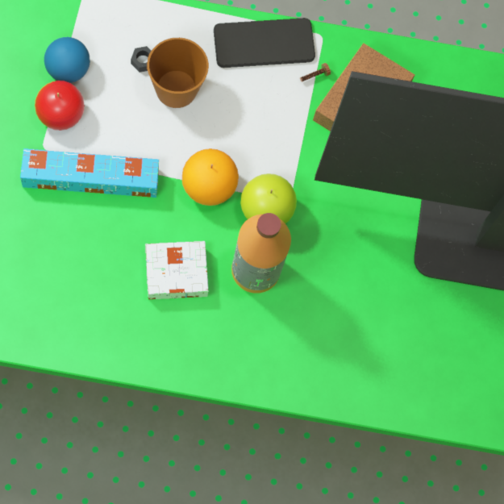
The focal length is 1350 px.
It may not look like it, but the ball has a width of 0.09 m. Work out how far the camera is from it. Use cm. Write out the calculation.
Actual size = 9.0 cm (as stated)
Edge pixels: (44, 60), (89, 60)
Size in the image = 89 − 44 = 45 px
Distance from the camera = focal length × actual size / size in the image = 1350 × 9.0 / 45 = 270.0 cm
